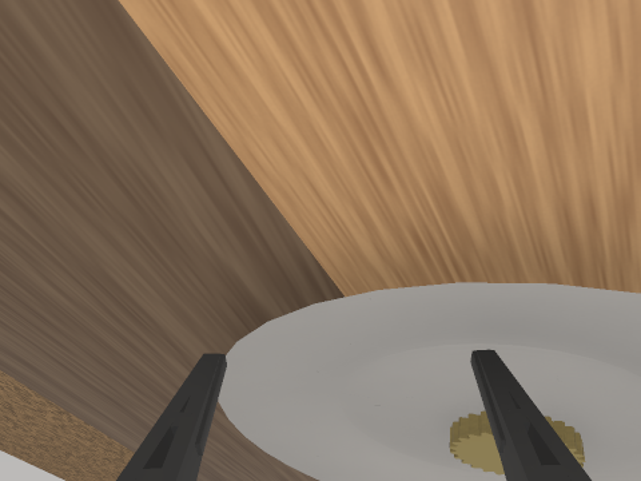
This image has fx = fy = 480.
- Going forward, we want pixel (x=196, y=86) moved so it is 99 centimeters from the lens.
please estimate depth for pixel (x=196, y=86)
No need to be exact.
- Relative to the camera, pixel (x=196, y=86) sits at a depth of 9 centimeters.
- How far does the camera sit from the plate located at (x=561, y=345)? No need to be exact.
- In camera coordinates, the plate located at (x=561, y=345) has a depth of 12 centimeters.
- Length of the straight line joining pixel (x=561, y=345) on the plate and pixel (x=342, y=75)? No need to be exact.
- Going straight from pixel (x=561, y=345) on the plate to pixel (x=342, y=75) covers 9 centimeters.
